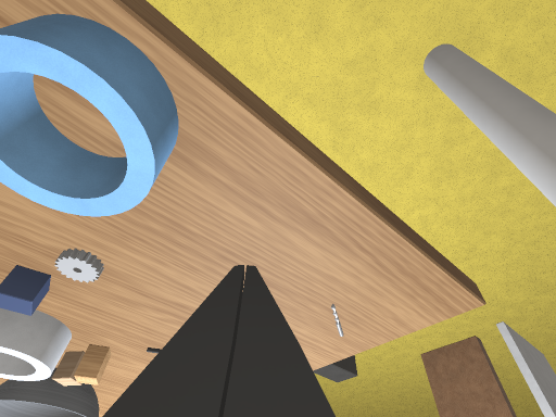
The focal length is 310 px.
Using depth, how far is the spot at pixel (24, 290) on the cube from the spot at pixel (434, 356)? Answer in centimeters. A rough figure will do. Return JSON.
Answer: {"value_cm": 223}
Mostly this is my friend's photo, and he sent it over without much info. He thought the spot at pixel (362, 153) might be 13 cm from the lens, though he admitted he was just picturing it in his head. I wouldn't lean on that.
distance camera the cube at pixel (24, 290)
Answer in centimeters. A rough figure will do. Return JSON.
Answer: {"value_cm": 31}
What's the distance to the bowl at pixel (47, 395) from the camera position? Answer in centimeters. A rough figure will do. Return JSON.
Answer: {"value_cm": 44}
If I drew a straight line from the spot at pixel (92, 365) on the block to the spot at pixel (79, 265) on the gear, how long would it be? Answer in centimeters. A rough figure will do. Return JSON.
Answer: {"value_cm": 21}
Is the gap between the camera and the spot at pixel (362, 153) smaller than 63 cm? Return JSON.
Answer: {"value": false}
